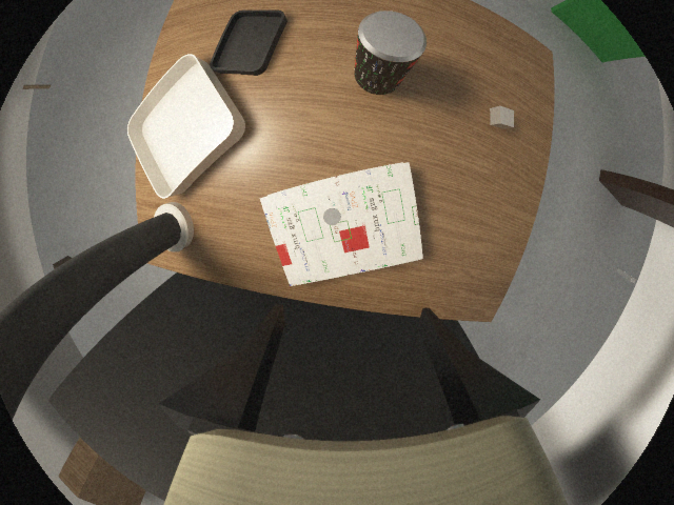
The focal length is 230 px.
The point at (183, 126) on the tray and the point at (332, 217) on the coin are 293 millimeters apart.
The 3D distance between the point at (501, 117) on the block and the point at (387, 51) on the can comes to 216 millimeters.
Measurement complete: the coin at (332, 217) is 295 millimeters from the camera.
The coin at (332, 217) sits 295 millimeters from the camera.
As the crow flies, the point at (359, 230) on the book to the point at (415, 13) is 371 millimeters.
